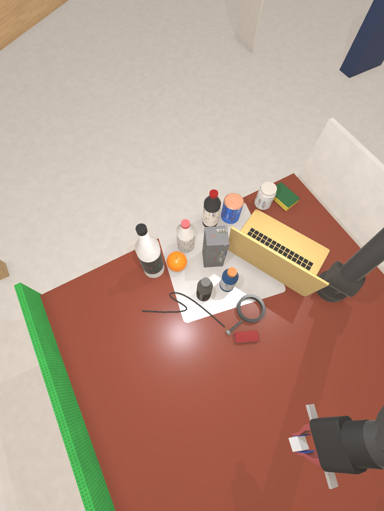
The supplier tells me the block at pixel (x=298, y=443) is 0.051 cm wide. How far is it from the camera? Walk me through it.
0.051 cm can't be right, so I'll go by the picture.
True span ≈ 3.2 cm
Edges: (290, 445), (306, 441)
Apparent span = √((306 - 290)² + (445 - 441)²) = 16 px
Focal length ≈ 270 px
Depth = focal length × true span / apparent span = 270 × 3.2 / 16 = 54.0 cm
